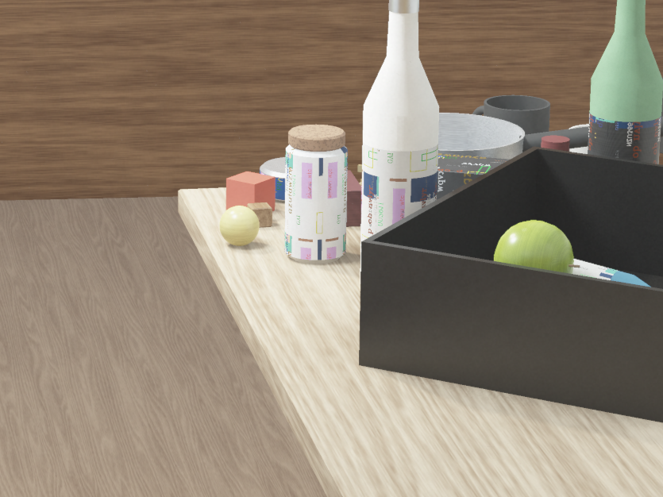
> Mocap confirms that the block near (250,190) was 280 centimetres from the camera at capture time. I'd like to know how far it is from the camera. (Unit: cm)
The depth of the block near (250,190) is 280cm.
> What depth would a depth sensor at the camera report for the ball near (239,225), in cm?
Measured from the camera, the ball near (239,225) is 268cm away.
